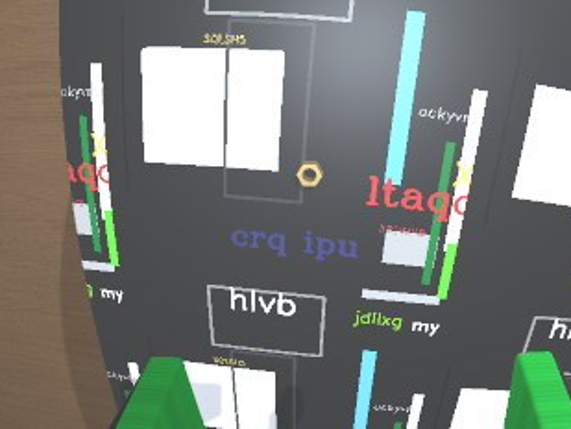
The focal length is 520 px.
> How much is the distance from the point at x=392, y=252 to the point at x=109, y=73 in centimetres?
20.6 cm
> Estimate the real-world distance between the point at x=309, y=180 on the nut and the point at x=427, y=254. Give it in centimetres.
8.7 cm
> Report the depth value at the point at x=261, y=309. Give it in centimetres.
34.9 cm
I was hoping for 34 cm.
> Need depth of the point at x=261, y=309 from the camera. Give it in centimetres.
34.9 cm
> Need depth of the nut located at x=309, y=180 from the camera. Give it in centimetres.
30.2 cm
